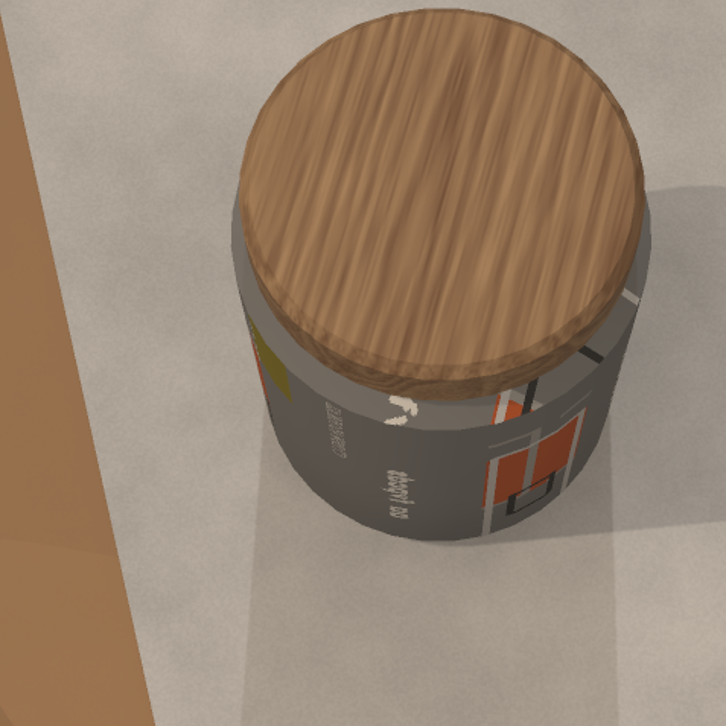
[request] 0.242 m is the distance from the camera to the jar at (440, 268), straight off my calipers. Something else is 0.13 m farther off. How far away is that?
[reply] Going by the figure you gave, it's 0.372 m.
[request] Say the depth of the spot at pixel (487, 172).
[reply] Depth: 0.246 m.
